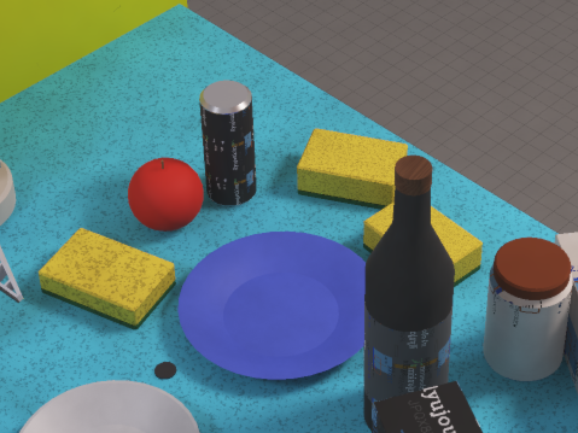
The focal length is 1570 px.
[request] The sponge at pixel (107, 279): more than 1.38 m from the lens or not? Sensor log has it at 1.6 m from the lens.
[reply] yep
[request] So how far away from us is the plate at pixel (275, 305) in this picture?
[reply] 1.6 m
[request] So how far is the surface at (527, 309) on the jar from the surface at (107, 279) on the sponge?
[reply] 0.43 m
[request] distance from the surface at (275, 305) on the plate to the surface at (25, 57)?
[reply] 0.48 m
